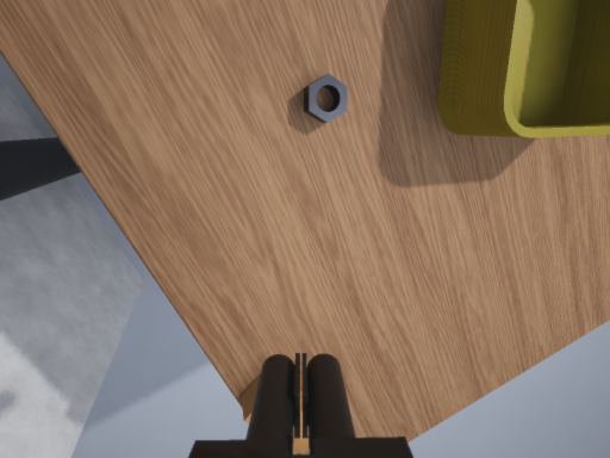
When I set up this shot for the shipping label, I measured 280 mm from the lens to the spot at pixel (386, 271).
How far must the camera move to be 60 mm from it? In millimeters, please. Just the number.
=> 220
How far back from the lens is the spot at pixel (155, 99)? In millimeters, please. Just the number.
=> 202
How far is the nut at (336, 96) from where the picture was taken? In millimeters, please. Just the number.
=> 222
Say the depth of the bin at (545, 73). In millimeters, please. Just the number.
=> 263
